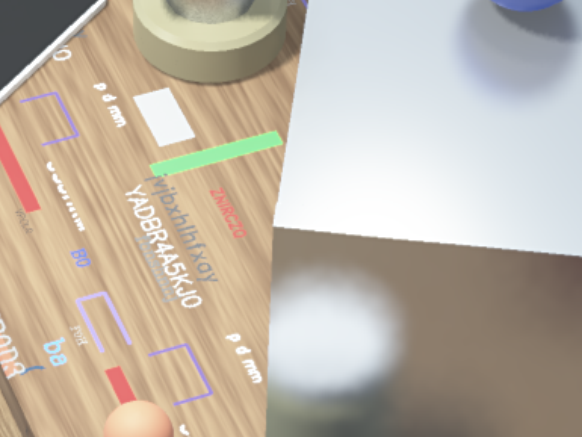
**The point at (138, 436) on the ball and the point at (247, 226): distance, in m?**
0.21 meters

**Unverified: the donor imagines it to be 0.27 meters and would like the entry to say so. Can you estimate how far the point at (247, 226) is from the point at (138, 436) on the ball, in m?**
0.21 meters or so.

